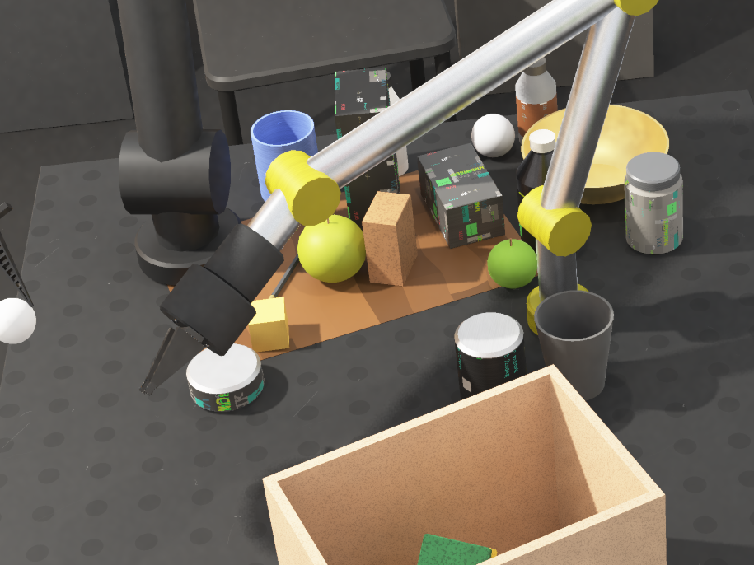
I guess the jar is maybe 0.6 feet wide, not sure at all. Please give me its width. About 0.2 feet.
